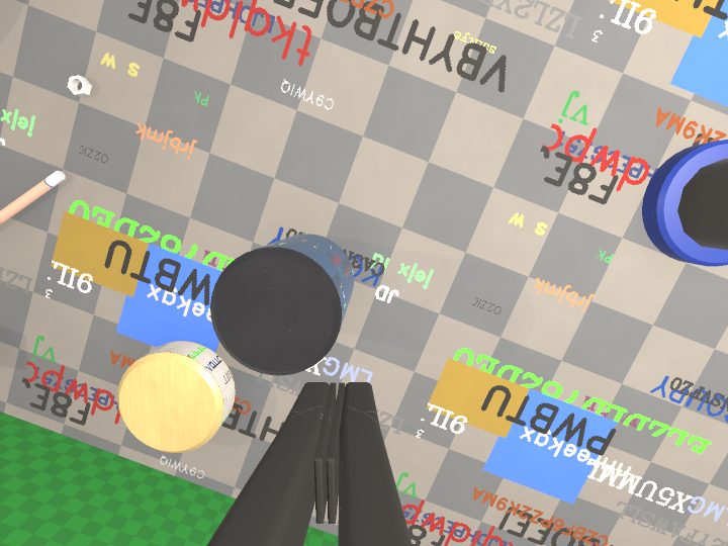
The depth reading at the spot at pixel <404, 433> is 0.351 meters.
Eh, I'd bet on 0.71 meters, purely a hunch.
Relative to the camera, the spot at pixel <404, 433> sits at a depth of 0.351 meters.
